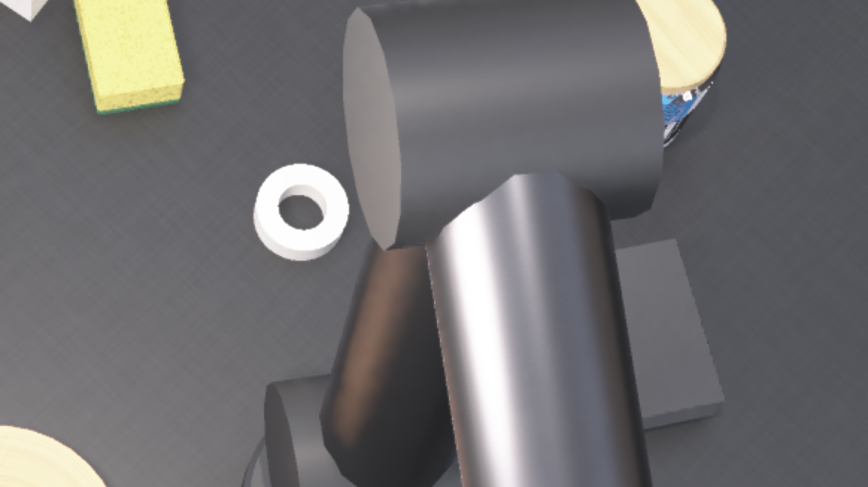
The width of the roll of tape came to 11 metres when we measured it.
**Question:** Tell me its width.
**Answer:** Roughly 0.06 metres. The 11 metres figure must have the wrong number or unit.

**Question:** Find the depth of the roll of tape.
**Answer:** roughly 1.6 metres

